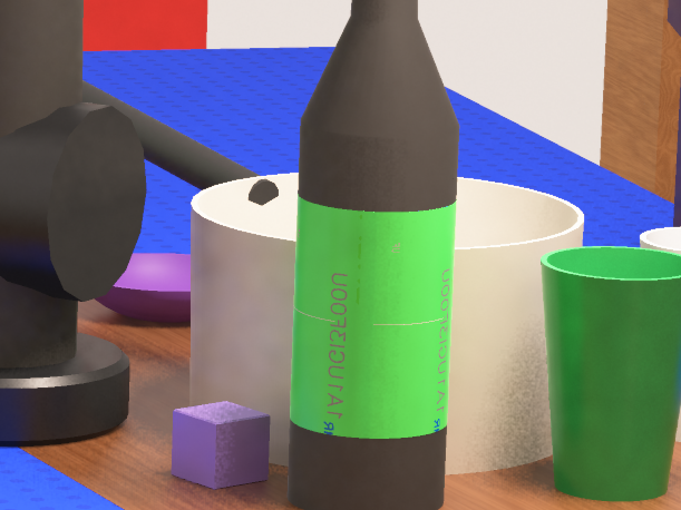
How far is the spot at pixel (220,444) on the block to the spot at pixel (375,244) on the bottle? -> 0.14 m
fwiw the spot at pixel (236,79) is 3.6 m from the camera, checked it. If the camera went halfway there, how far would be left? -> 1.8 m
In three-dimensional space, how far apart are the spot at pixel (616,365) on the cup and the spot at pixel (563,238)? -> 0.1 m
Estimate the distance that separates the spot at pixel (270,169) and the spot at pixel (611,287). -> 0.86 m
